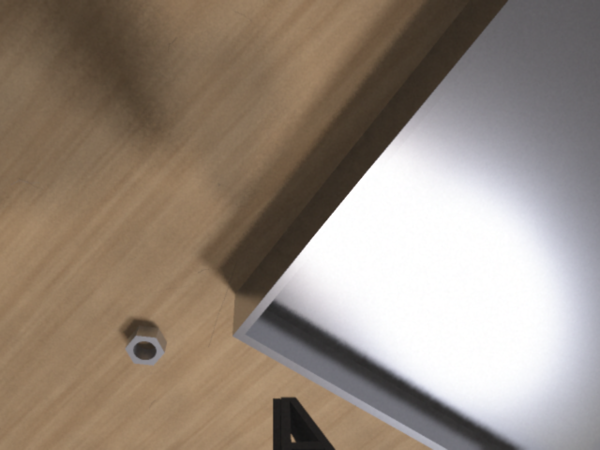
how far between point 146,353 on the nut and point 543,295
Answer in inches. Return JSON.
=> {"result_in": 6.1}
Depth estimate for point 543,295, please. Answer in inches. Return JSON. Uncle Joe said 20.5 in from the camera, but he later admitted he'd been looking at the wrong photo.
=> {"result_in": 8.9}
